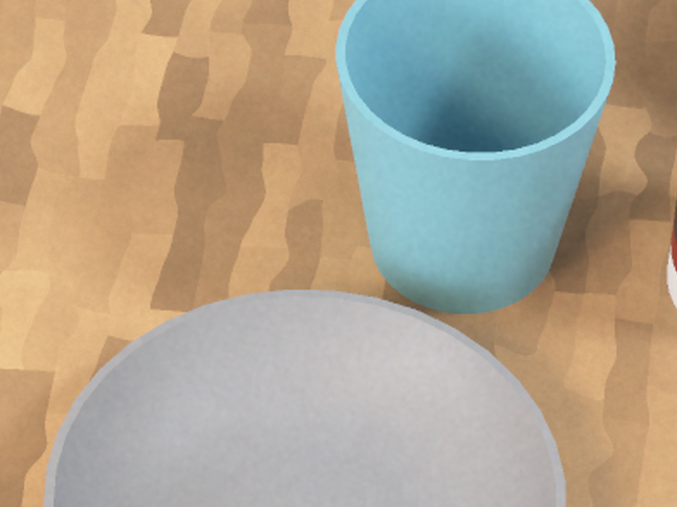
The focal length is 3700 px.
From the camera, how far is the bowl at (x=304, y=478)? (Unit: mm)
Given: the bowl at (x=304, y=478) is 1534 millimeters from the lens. 1534 millimeters
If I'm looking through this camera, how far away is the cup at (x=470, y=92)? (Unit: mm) 1611 millimeters
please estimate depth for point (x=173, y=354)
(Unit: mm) 1542 millimeters
